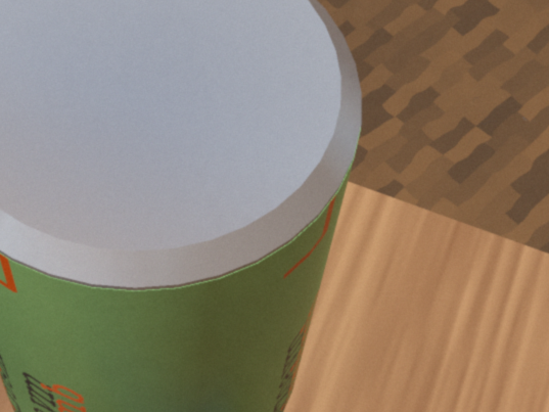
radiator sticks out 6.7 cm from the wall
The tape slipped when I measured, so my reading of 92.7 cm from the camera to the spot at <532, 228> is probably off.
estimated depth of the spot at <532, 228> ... 66.5 cm
